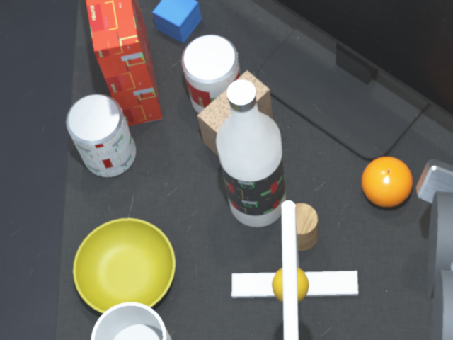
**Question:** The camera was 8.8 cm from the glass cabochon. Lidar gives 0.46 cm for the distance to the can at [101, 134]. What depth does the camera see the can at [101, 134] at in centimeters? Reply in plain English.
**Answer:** I think there's been a mix-up: it looks like 128.4 cm, not 0.46 cm.

